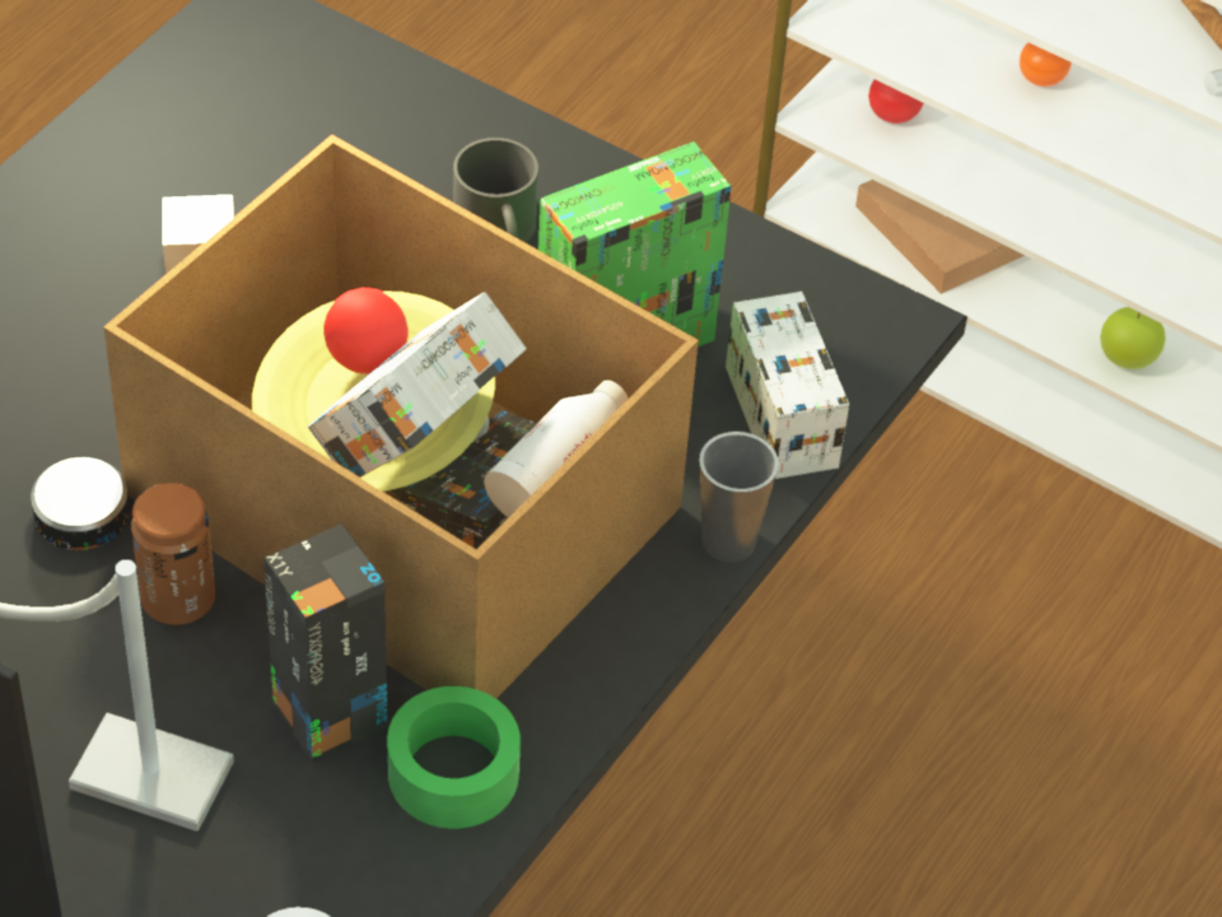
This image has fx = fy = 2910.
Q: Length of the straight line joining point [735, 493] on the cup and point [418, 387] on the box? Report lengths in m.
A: 0.3 meters
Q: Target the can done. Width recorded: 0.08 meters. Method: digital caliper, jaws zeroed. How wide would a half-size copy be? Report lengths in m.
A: 0.04 meters
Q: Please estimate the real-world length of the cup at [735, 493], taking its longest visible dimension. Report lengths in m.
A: 0.11 meters
